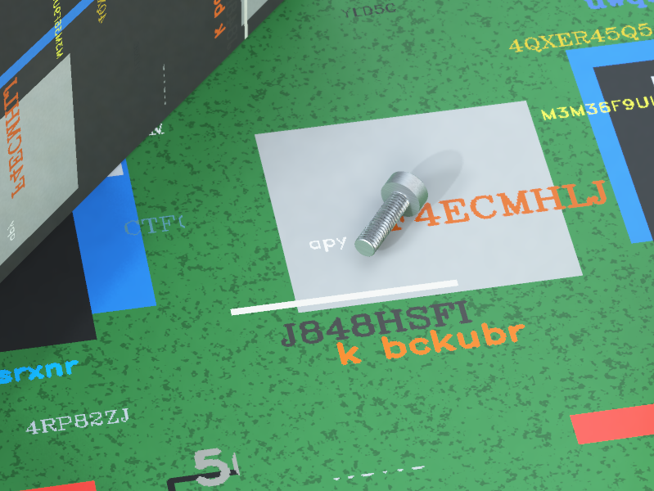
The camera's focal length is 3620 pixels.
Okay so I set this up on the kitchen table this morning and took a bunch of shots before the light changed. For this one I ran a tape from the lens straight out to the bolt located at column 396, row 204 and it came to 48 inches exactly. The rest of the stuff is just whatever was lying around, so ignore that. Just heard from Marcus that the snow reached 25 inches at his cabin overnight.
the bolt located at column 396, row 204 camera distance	48 inches
